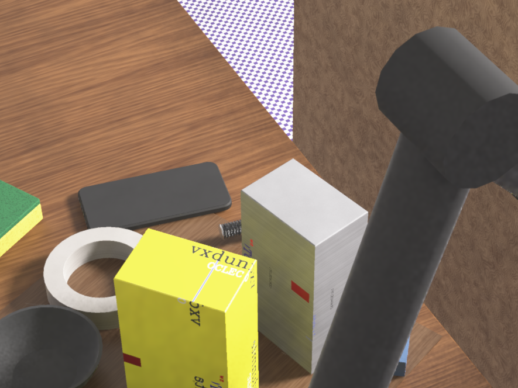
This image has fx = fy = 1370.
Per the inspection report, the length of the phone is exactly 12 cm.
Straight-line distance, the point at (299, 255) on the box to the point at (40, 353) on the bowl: 22 cm.
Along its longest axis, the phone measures 12 cm.
